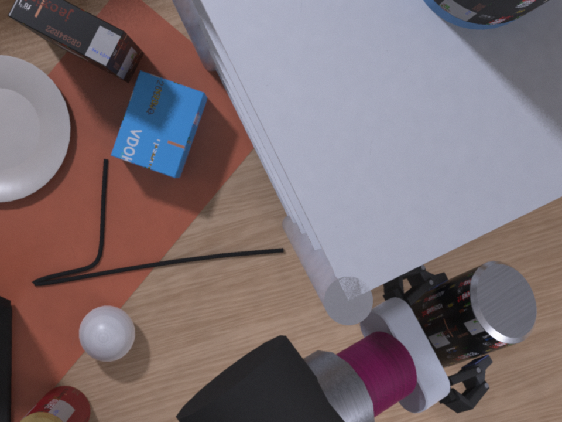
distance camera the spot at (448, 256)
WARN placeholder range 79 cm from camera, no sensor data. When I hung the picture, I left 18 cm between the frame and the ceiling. Approximately 112.9 cm.
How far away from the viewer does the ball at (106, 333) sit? Approximately 106.6 cm.
